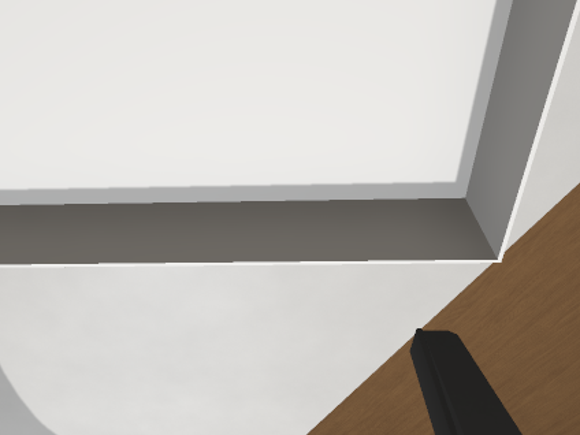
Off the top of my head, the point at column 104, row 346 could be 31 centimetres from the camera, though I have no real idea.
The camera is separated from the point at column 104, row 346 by 39 centimetres.
